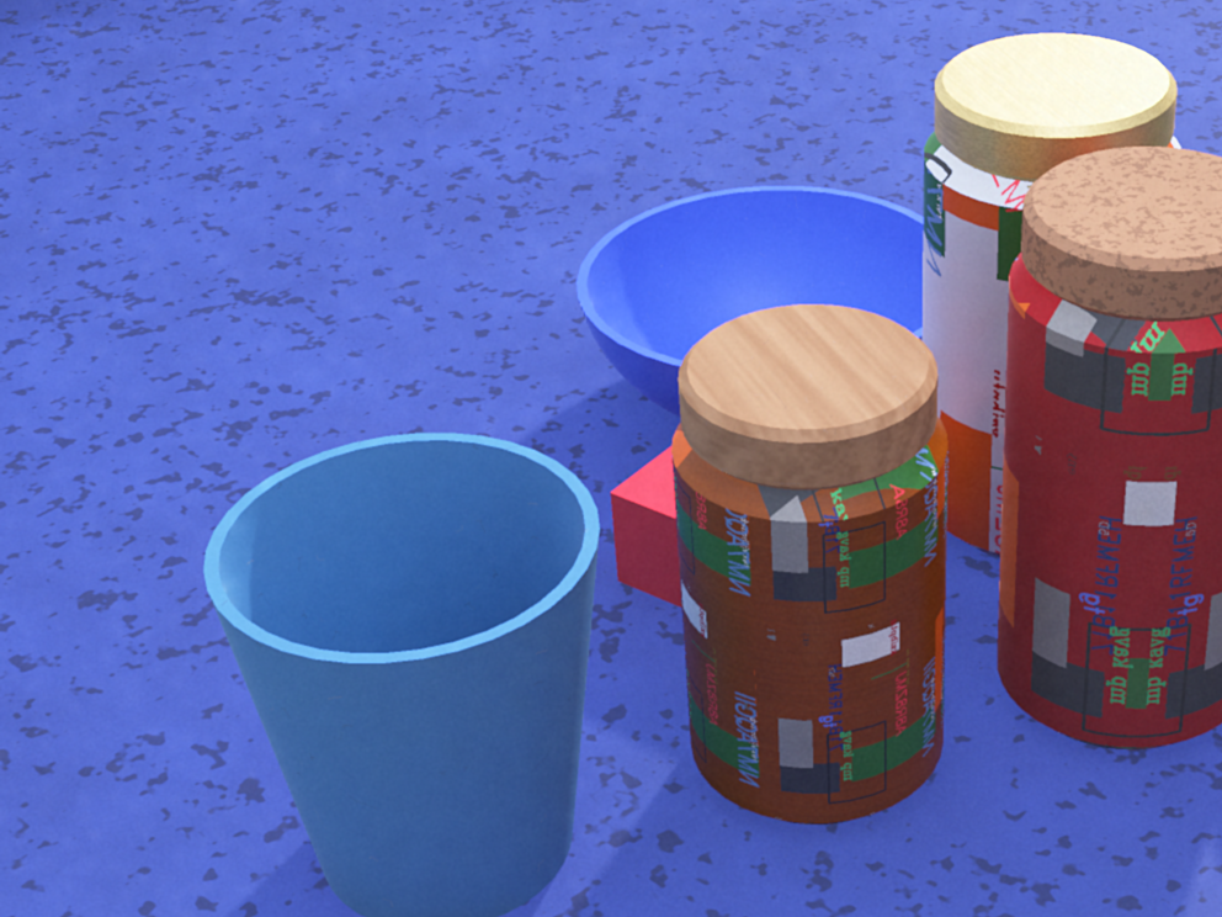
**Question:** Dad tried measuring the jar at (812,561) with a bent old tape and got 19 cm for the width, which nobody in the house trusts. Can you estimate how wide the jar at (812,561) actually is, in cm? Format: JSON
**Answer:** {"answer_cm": 5.8}

